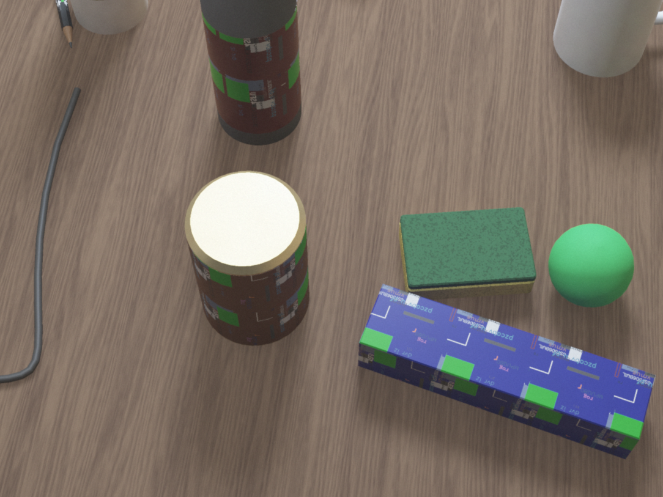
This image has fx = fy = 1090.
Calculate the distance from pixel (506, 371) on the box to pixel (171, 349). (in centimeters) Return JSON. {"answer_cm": 22.5}
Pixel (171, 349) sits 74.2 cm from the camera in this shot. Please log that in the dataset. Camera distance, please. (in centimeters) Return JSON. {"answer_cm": 74.2}
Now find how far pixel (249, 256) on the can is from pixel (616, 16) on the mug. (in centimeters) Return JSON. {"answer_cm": 34}
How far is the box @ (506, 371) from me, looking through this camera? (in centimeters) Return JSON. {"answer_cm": 69.1}
